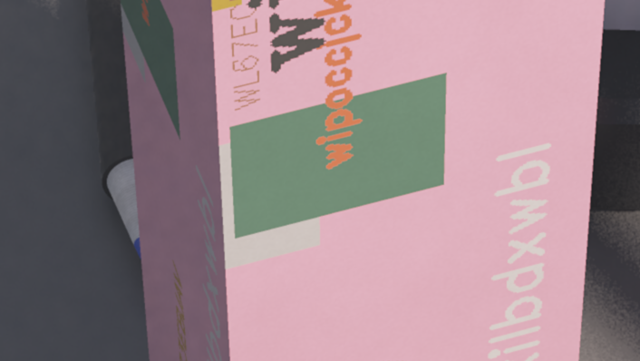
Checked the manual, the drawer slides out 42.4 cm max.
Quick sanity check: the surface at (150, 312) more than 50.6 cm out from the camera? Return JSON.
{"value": true}
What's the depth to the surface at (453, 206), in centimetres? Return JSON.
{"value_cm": 55.5}
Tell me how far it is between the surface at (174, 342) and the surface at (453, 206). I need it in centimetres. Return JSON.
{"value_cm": 8.8}
